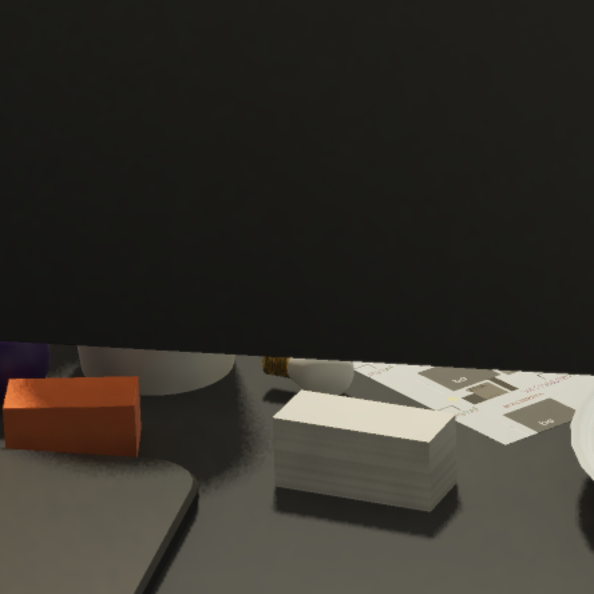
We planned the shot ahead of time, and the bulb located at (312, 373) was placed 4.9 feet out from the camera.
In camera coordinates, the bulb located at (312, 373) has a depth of 4.9 feet.
